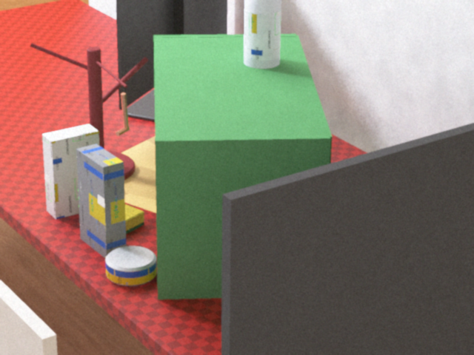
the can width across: 0.08 meters.
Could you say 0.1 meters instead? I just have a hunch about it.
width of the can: 0.08 meters.
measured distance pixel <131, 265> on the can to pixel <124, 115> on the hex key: 0.33 meters.
